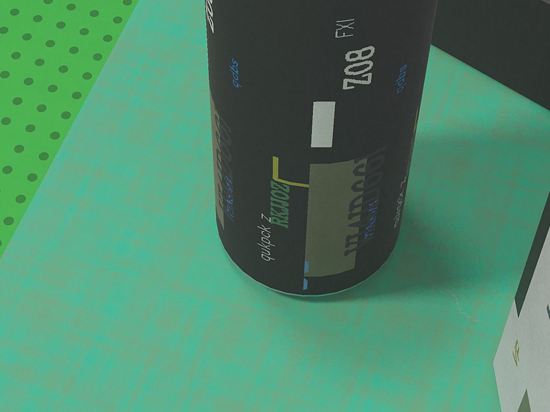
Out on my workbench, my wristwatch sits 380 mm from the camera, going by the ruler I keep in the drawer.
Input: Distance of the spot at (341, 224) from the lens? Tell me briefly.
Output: It's about 341 mm away.
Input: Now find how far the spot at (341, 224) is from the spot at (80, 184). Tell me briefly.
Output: It comes to 93 mm.
